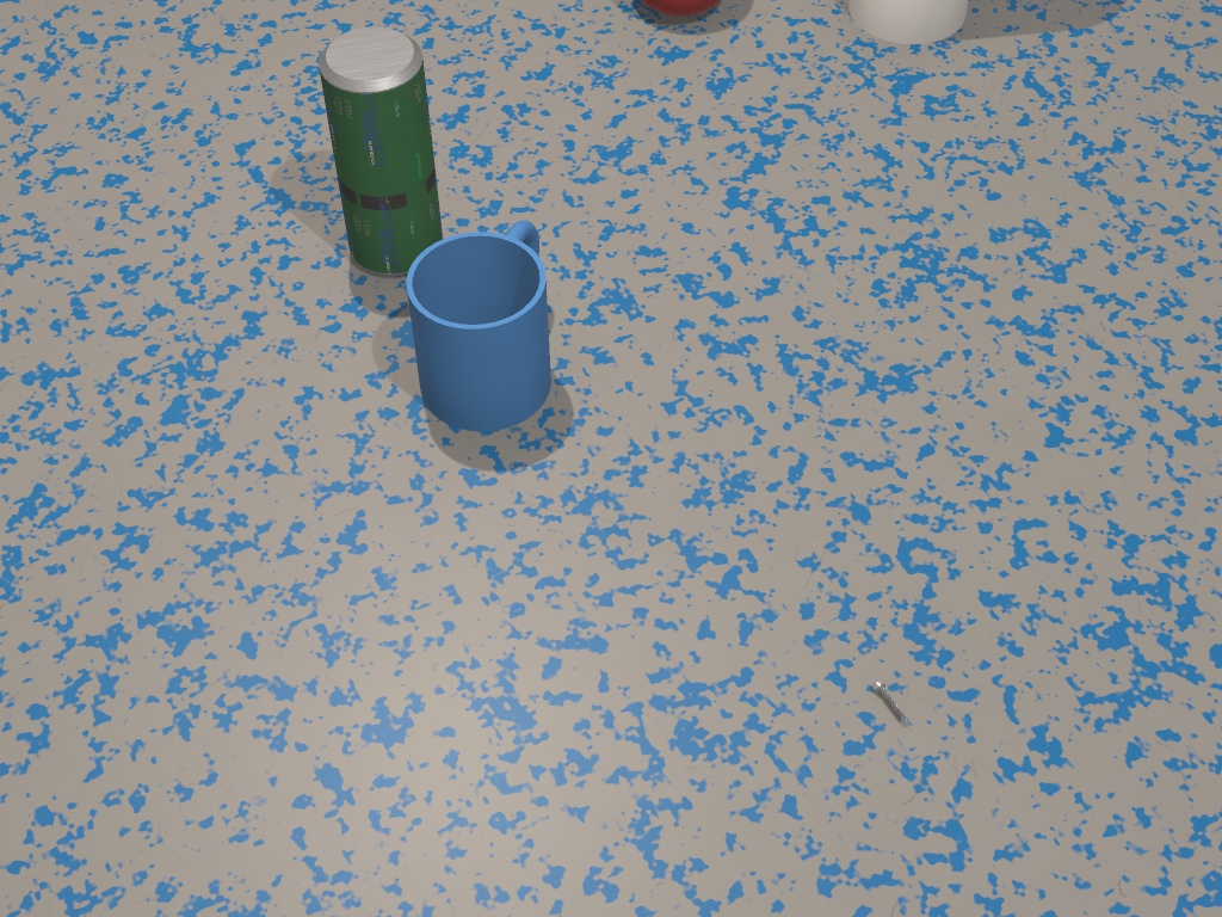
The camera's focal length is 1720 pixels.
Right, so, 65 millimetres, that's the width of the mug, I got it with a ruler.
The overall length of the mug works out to 98 millimetres.
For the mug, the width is 65 millimetres.
